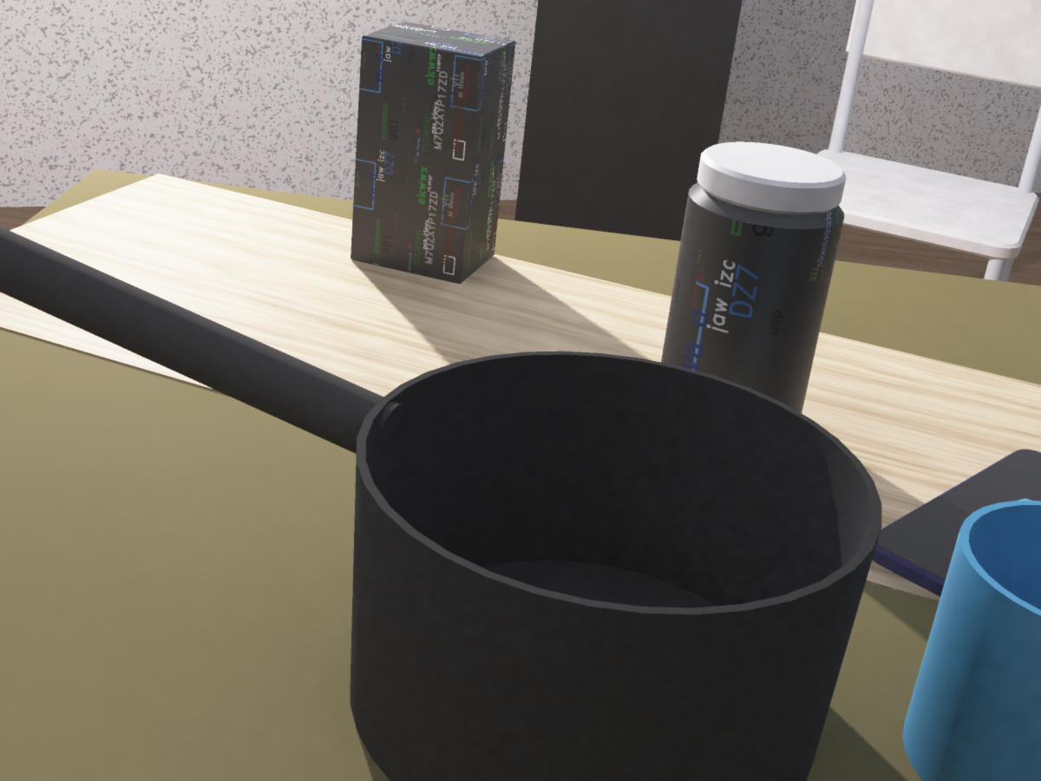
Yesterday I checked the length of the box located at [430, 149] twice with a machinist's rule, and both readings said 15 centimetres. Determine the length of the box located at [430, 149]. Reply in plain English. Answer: 15 centimetres end to end.
